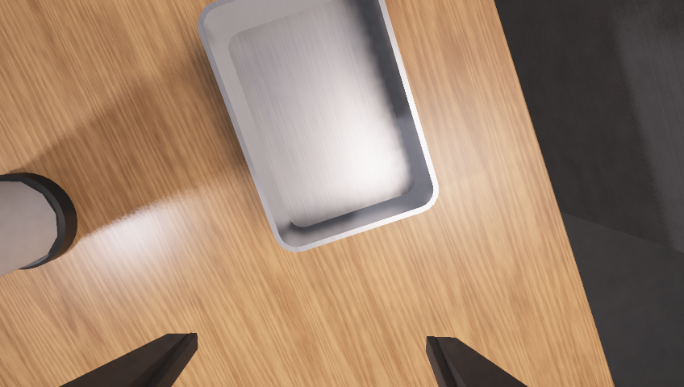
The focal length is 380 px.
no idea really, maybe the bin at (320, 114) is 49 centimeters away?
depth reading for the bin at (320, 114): 35.4 centimeters
